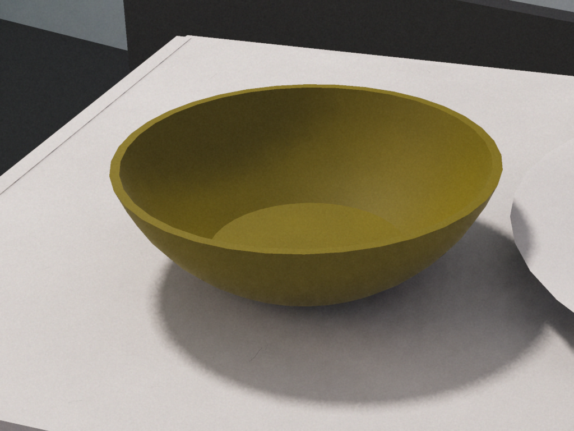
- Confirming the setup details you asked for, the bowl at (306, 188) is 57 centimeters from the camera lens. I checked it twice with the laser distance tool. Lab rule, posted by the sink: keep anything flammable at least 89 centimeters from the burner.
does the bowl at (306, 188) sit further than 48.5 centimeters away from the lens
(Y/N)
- Y.
